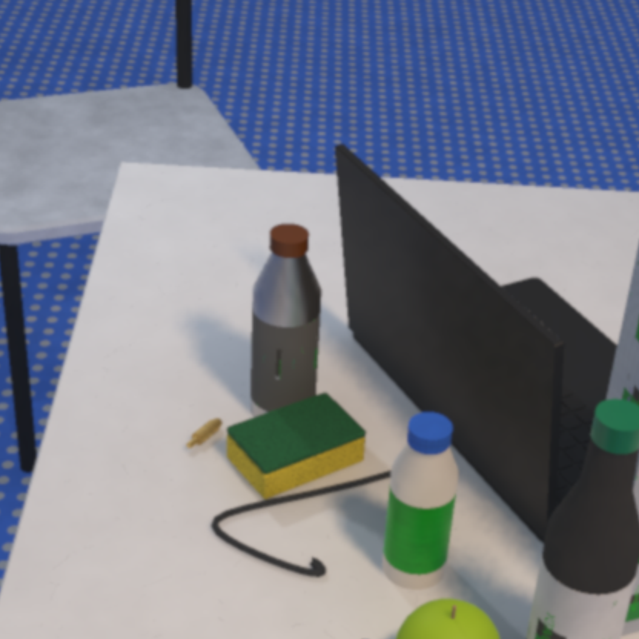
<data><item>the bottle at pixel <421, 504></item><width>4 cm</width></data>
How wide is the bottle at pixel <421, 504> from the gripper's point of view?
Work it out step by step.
True size ≈ 4.0 cm, as given
There's nothing to calculate: the width is 4.0 cm.
